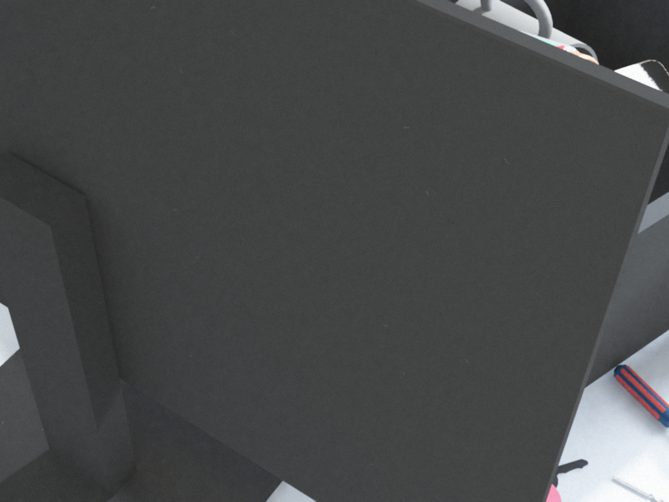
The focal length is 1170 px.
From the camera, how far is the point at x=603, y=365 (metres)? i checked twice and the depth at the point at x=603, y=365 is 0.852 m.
0.852 m
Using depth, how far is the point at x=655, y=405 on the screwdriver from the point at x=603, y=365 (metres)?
0.046 m
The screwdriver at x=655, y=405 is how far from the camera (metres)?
0.836 m
